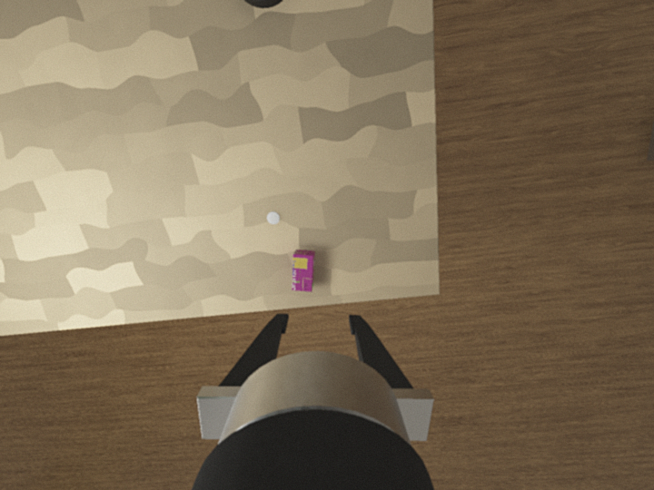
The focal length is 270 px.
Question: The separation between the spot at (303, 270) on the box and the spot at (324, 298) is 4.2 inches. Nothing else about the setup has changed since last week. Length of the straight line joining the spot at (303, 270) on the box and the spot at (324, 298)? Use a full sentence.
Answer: A string stretched from the spot at (303, 270) on the box to the spot at (324, 298) would measure 4.2 inches.

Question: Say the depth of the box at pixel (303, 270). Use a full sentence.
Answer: Relative to the camera, the box at pixel (303, 270) sits at a depth of 24.1 inches.

